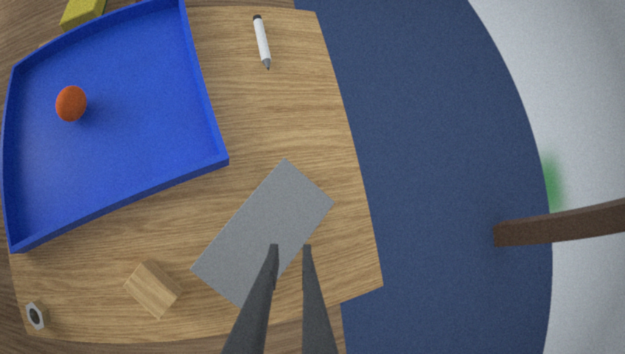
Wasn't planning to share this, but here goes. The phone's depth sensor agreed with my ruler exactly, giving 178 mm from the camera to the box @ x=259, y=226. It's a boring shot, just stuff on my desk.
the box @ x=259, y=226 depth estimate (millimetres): 178
